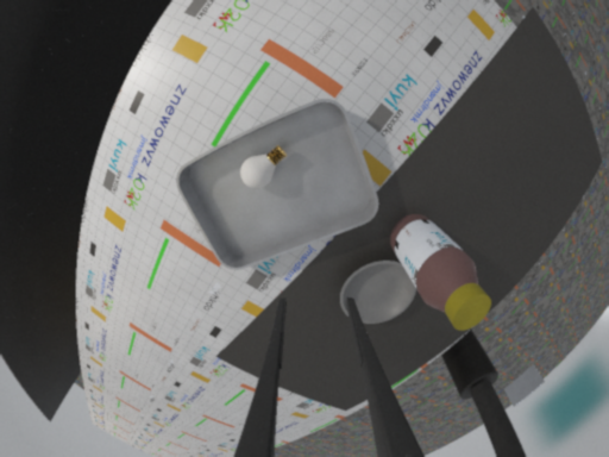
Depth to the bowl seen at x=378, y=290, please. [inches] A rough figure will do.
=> 10
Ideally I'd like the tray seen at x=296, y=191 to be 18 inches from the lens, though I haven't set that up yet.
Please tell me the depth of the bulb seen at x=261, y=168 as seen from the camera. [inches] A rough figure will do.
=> 7
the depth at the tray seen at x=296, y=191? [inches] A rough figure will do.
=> 9
